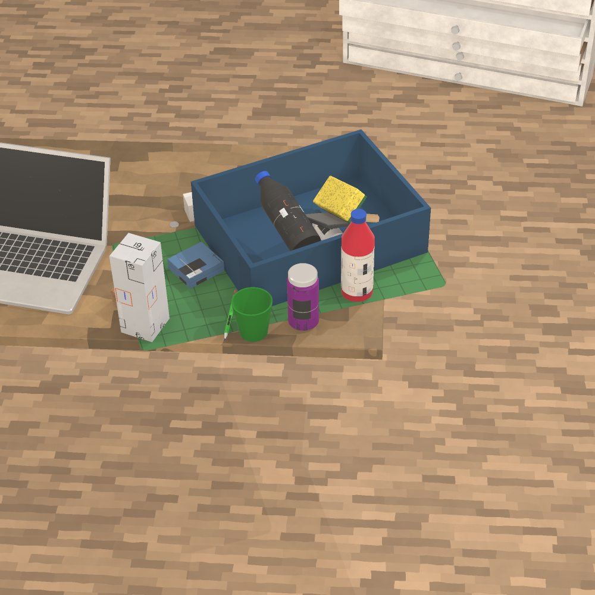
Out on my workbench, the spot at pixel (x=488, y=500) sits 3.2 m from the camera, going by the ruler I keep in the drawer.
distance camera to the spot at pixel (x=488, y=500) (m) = 3.2
